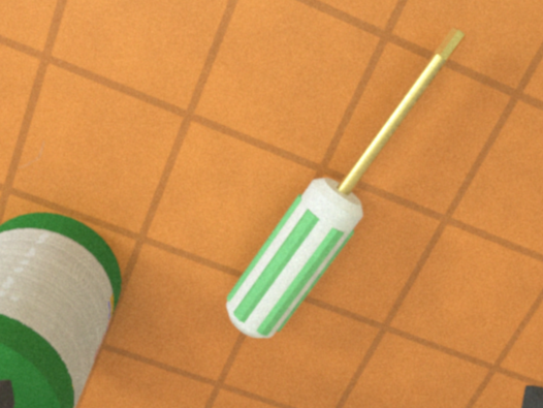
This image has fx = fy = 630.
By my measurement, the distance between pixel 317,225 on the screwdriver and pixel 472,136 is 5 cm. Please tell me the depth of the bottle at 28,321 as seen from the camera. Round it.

The camera is 13 cm from the bottle at 28,321.

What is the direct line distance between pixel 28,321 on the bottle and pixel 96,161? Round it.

Straight line: 5 cm.

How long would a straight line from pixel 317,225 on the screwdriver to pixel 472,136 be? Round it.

Straight line: 5 cm.

